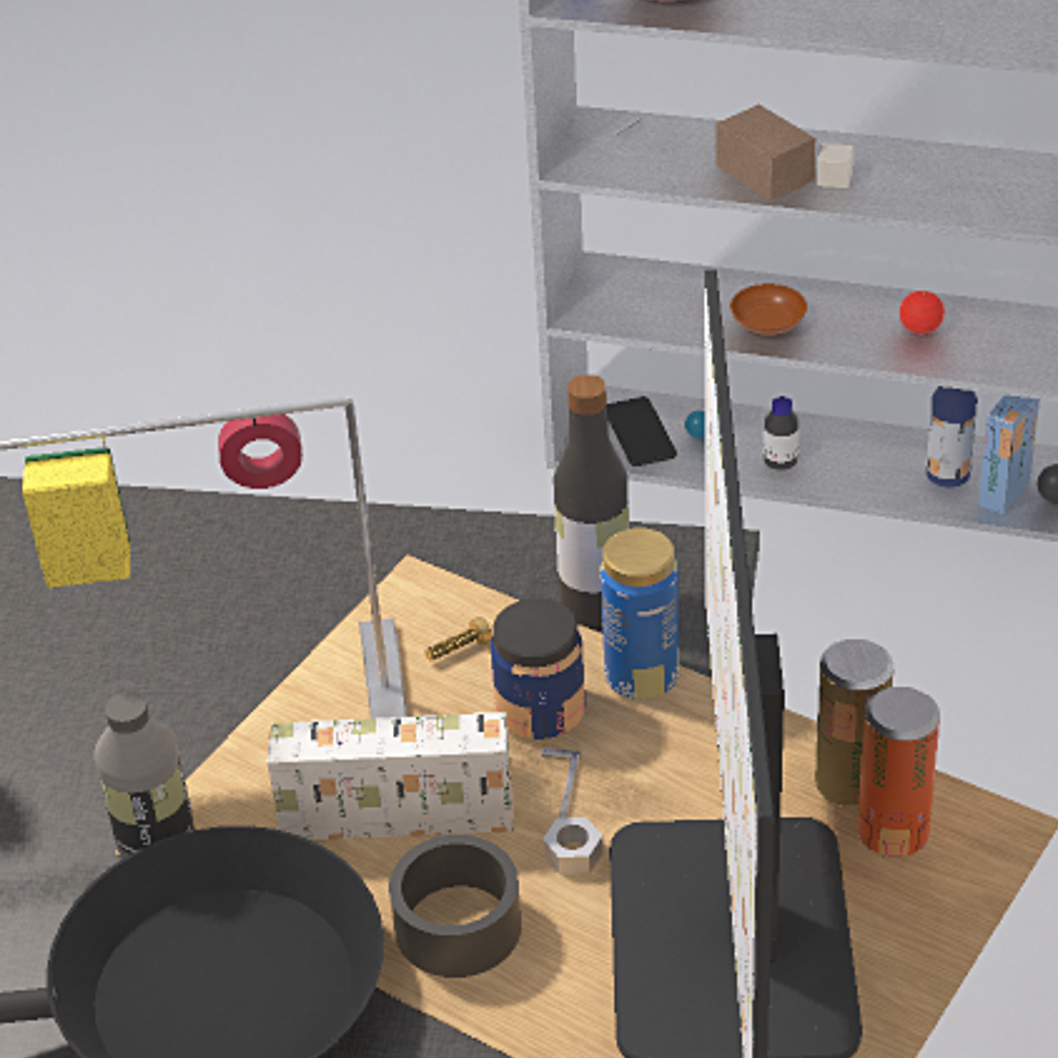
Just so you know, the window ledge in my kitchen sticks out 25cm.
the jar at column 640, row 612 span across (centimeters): 6
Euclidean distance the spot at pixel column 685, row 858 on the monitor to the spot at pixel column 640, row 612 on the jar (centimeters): 20
